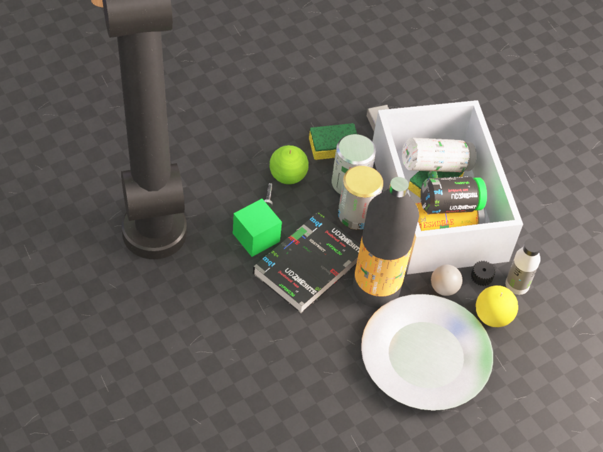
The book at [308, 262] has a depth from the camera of 7 ft.
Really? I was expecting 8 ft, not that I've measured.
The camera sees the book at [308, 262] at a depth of 7 ft.
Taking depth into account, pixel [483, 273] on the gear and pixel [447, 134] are 1 ft apart.
